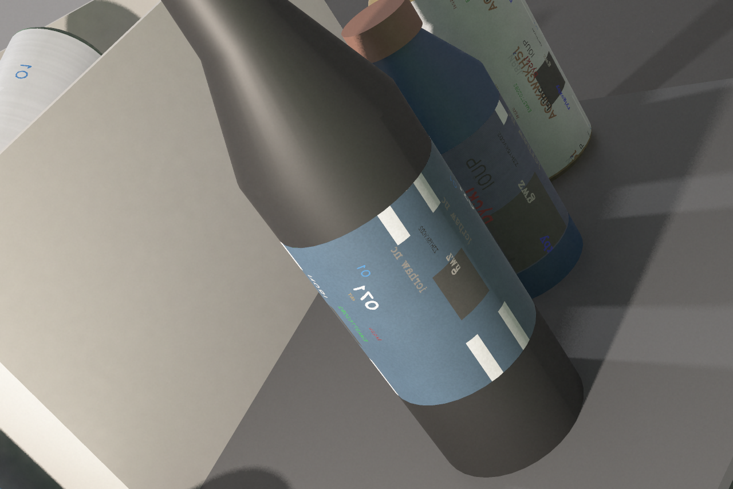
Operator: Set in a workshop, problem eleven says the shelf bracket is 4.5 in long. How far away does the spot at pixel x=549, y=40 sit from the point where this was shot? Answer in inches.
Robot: 117.3 in
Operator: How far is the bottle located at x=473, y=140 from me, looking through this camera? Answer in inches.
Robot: 15 in
